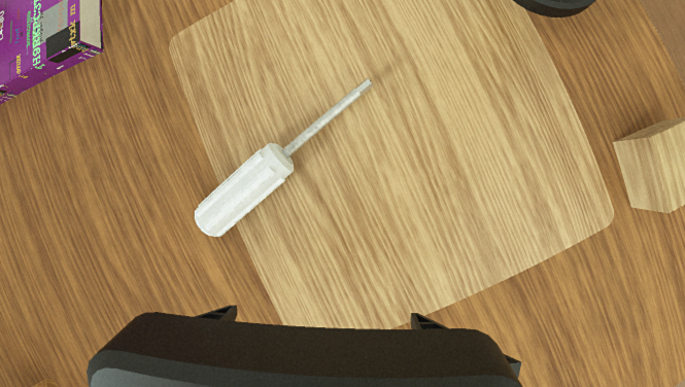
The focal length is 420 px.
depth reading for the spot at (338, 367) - 8.9 cm
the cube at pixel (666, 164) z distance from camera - 19.3 cm
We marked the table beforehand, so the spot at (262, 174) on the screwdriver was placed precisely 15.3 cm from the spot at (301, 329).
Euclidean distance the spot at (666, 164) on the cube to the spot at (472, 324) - 16.1 cm
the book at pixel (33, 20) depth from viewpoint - 26.4 cm
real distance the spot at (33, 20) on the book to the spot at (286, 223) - 27.7 cm
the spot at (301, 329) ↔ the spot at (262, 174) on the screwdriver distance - 15.3 cm
